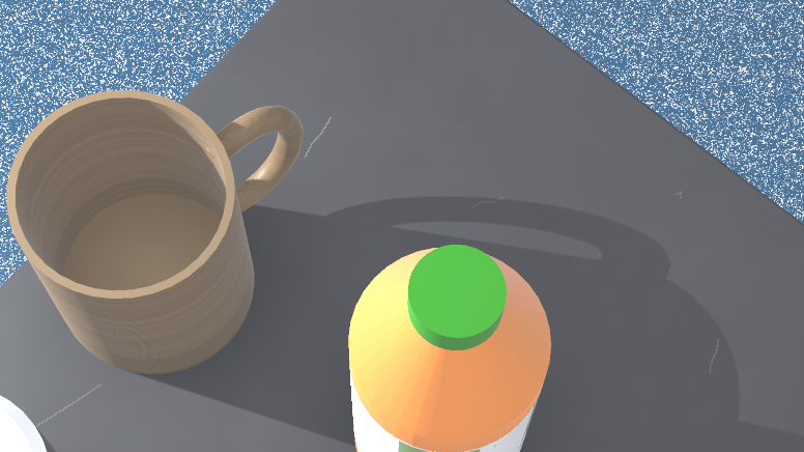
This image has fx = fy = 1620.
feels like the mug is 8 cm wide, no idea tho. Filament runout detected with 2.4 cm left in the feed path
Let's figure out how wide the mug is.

approximately 9.4 cm

